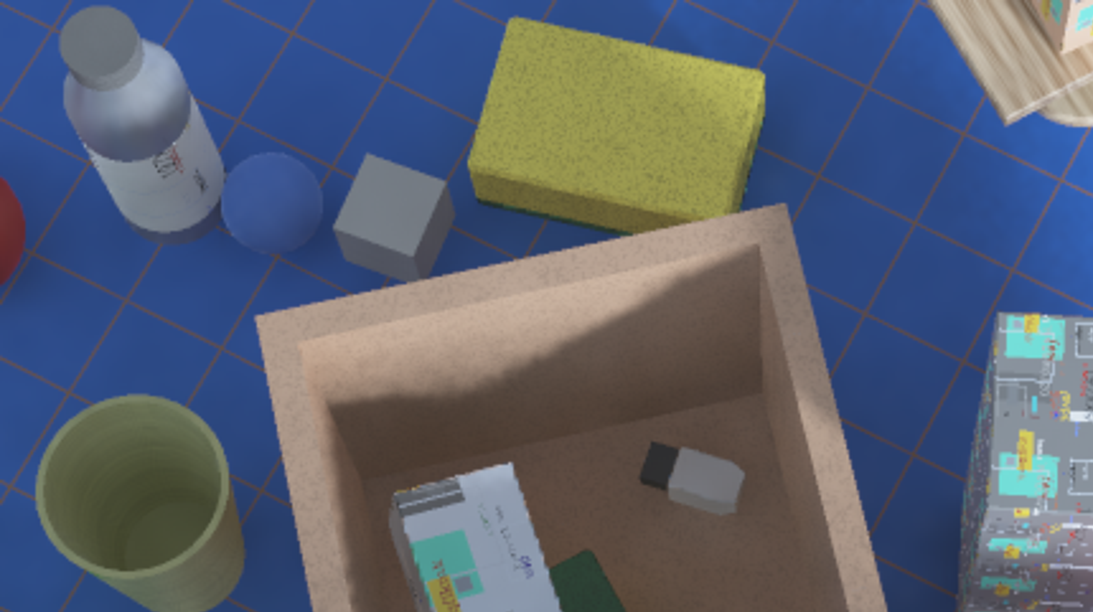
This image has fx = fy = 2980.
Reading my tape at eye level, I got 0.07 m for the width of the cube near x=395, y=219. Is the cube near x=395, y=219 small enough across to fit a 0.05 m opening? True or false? false
